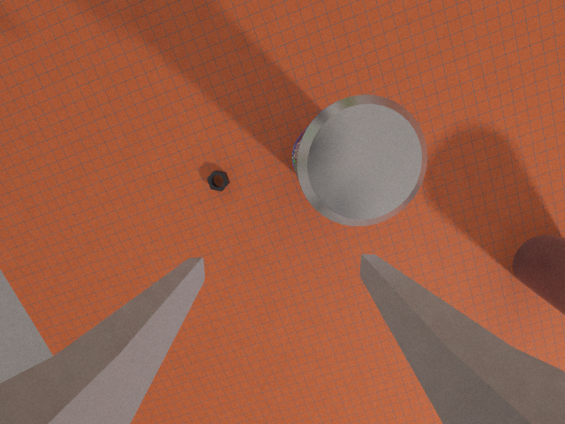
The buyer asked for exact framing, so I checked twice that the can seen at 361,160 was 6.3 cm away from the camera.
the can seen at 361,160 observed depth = 6.3 cm
